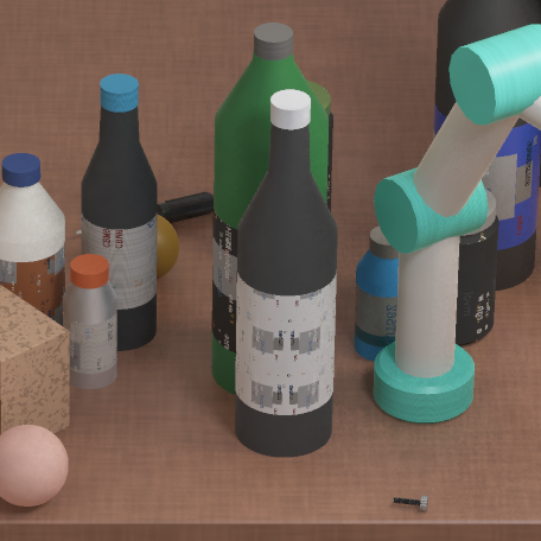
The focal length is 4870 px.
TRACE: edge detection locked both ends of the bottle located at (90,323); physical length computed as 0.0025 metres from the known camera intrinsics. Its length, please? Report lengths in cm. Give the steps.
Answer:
0.0025 metres can't be right, so I'll go by the picture.
Distance from the camera ≈ 382.0 cm
Edges: (90, 254), (90, 388)
Apparent span = 388 − 254 = 134 px
Actual span = distance from the camera × apparent span / focal length = 382.0 × 134 / 4870 = 10.5 cm
